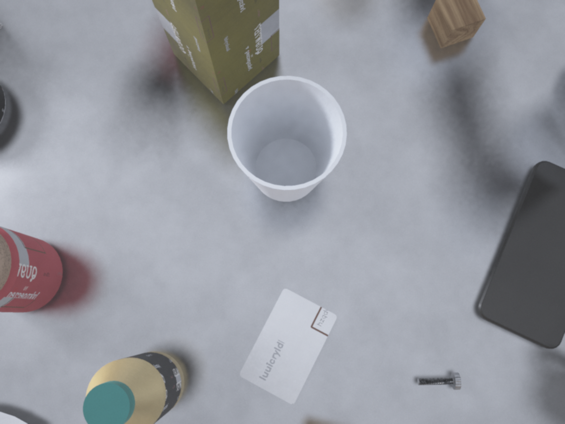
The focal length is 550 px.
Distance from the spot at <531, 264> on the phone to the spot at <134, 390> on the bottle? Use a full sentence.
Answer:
Between the spot at <134, 390> on the bottle and the spot at <531, 264> on the phone, the distance is 35.2cm.
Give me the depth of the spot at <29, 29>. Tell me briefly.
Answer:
The depth of the spot at <29, 29> is 54.3cm.
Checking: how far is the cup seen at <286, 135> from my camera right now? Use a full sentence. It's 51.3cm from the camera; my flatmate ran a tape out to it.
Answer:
The z-distance from the camera to the cup seen at <286, 135> is 51.3cm.
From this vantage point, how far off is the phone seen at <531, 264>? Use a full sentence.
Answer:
The range from the camera to the phone seen at <531, 264> is 49.2cm.
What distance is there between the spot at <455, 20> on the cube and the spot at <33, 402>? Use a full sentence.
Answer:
Measured point to point, the spot at <455, 20> on the cube and the spot at <33, 402> are 50.9cm apart.
